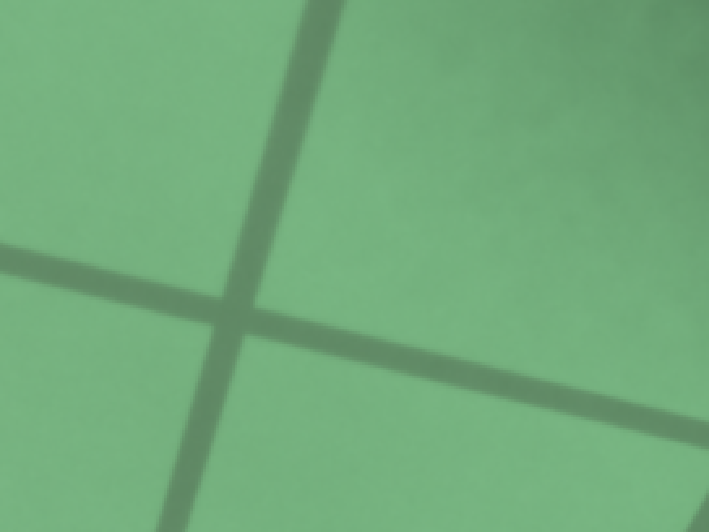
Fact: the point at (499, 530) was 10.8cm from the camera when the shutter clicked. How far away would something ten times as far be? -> 108cm
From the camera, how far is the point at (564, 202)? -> 9.4cm
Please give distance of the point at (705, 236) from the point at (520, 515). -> 3cm
